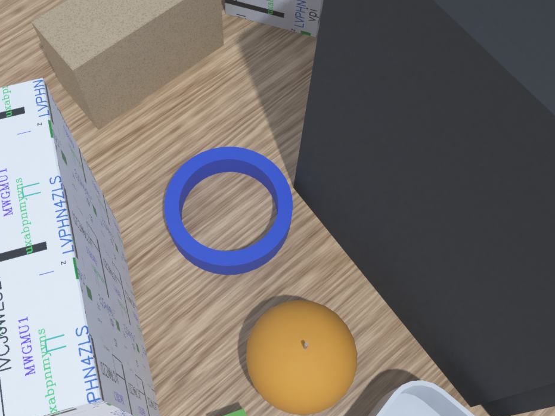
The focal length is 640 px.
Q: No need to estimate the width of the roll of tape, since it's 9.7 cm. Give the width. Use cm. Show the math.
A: Real span = 9.7 cm (from the question)
Answer: 9.7 cm
